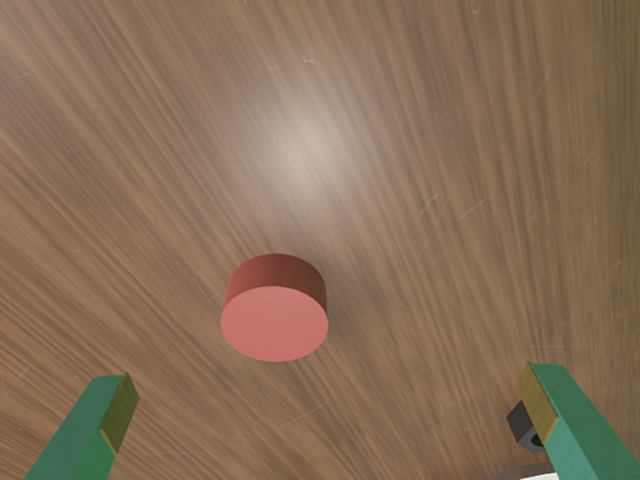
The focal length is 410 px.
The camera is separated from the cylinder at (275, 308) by 0.17 metres.
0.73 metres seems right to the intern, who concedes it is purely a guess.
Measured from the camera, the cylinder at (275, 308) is 0.17 metres away.
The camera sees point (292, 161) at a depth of 0.16 metres.
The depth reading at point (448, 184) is 0.17 metres.
